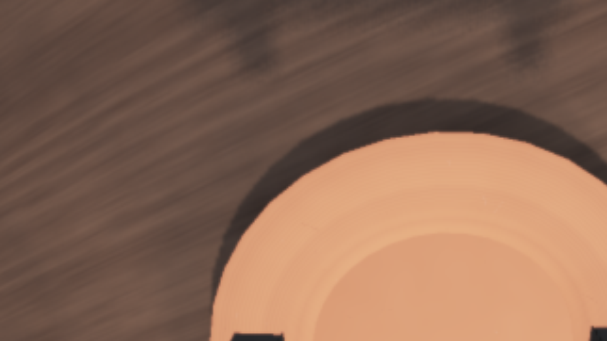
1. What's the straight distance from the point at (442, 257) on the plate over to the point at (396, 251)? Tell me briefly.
roughly 20 millimeters
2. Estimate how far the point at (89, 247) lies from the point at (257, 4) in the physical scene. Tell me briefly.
It's about 140 millimeters.
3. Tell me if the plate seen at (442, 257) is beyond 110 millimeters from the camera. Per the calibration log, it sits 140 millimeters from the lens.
Yes
